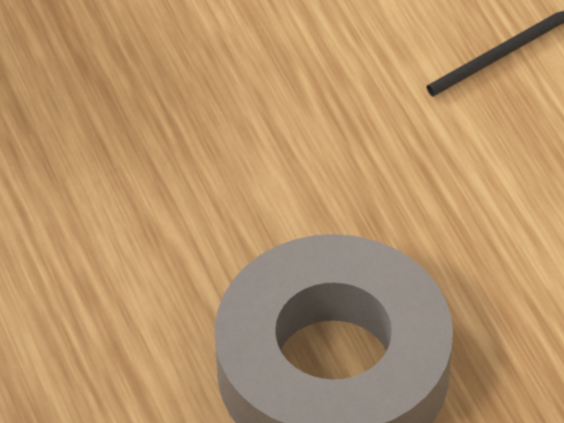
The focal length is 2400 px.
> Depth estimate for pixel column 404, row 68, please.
74 cm
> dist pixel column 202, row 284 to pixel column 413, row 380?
7.7 cm
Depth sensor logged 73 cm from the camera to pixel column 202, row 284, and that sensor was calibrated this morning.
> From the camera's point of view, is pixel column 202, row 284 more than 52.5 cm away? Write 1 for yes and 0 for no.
1
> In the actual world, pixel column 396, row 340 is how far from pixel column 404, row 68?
12.1 cm
